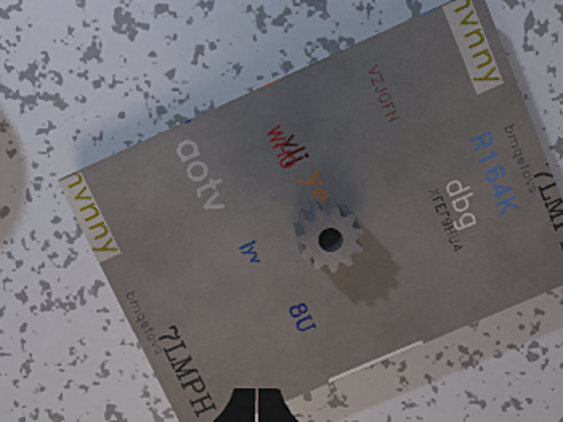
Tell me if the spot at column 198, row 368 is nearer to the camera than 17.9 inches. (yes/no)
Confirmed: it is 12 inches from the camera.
Yes
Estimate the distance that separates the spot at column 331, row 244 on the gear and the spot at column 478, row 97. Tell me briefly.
4.8 inches
